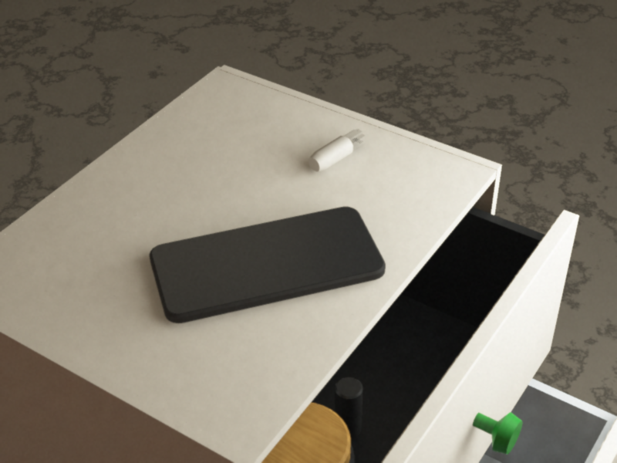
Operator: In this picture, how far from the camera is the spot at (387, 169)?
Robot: approx. 75.2 centimeters
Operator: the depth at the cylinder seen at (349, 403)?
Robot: approx. 72.8 centimeters
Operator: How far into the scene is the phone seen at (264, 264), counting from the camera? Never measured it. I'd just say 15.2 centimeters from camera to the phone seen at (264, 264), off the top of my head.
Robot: approx. 66.6 centimeters
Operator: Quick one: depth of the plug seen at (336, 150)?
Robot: approx. 74.9 centimeters
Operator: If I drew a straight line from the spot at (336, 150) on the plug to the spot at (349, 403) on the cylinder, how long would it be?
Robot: approx. 18.3 centimeters
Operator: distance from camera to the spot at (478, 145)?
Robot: approx. 180.9 centimeters
